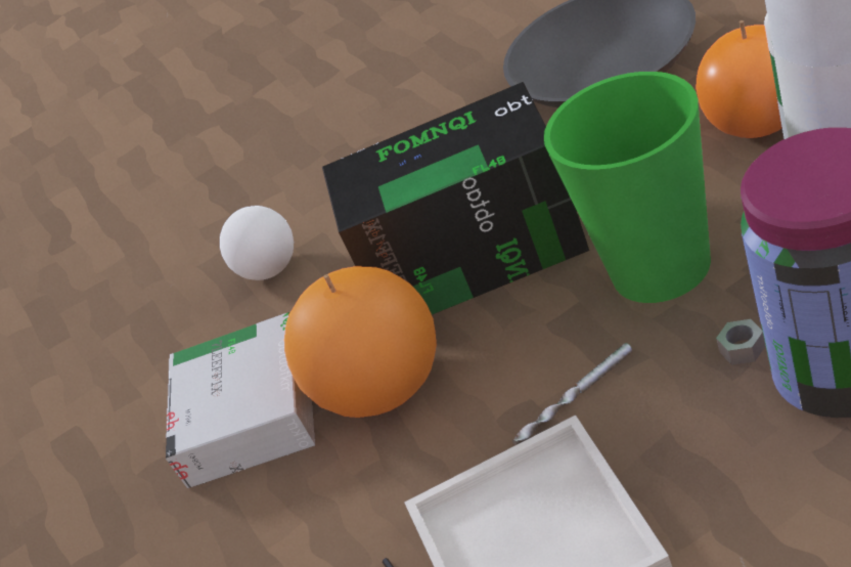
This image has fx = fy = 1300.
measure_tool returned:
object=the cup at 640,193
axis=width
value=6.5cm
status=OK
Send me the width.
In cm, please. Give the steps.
Real size = 6.5 cm, as given
So the width is 6.5 cm.
